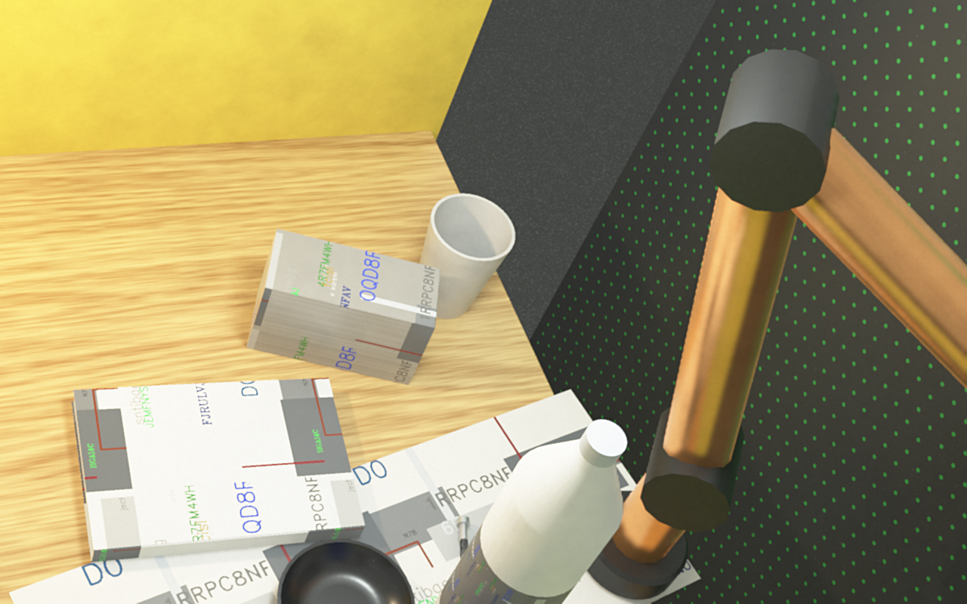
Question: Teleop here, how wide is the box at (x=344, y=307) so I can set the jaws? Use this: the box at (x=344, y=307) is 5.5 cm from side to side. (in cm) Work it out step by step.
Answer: Actual span = 5.5 cm (from the question)
No estimate is needed, so the answer is 5.5 cm.
